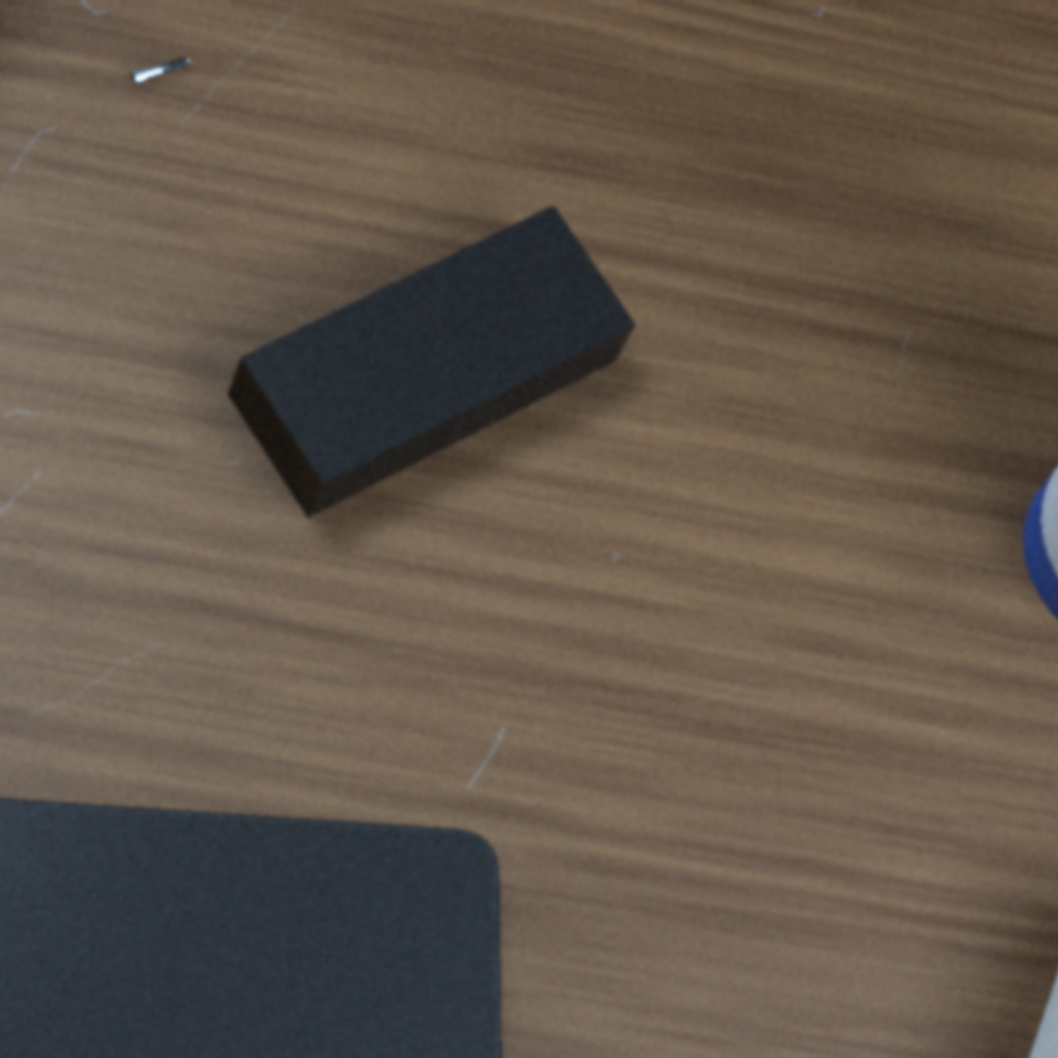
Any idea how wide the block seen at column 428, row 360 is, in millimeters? 47 mm
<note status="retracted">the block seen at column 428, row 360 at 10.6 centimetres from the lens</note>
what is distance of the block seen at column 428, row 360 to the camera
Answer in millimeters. 1006 mm
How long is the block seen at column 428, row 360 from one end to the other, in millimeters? 108 mm
